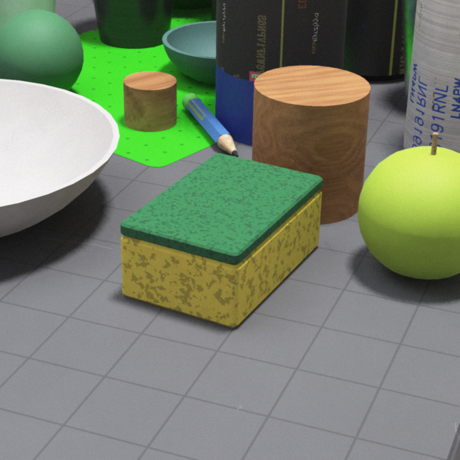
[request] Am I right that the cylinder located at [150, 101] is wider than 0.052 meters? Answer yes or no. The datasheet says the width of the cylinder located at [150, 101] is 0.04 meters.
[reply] No
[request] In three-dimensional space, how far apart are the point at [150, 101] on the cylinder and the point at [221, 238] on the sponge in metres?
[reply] 0.27
